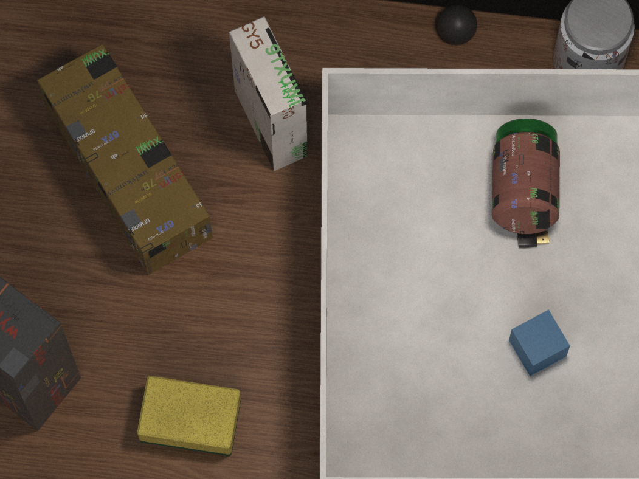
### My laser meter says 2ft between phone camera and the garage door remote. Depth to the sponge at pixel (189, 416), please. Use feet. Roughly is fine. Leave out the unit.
8

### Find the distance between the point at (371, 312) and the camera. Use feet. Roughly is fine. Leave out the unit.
8

